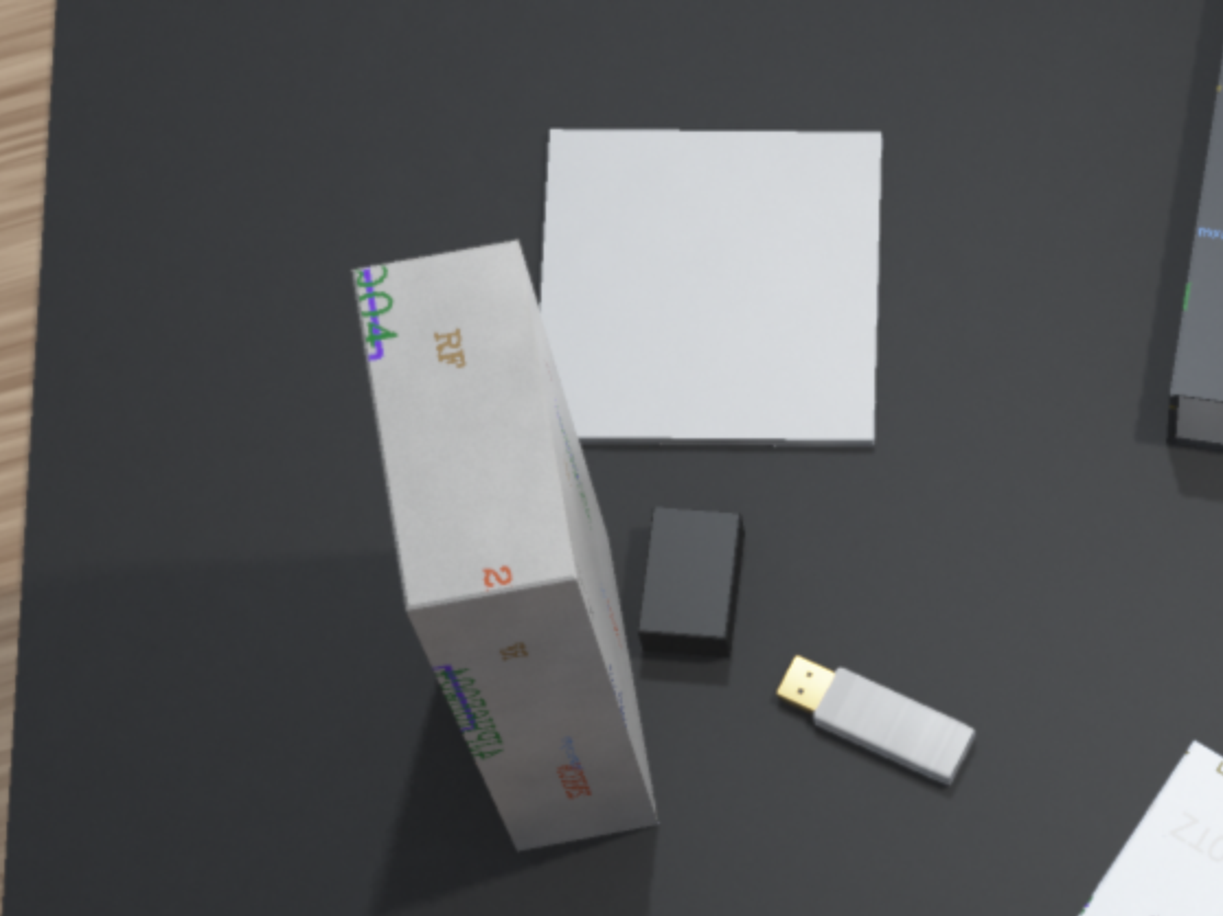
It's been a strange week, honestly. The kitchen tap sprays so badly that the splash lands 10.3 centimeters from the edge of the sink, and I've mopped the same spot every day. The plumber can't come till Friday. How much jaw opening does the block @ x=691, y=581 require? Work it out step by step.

Depth ≈ 103.9 cm
Opposite edges: (646, 577), (737, 587)
Size in the image = sqrt((737 - 646)^2 + (587 - 577)^2) = 92 px
Focal length ≈ 3850 px
True size = depth * size in the image / focal length = 103.9 * 92 / 3850 = 2.5 cm
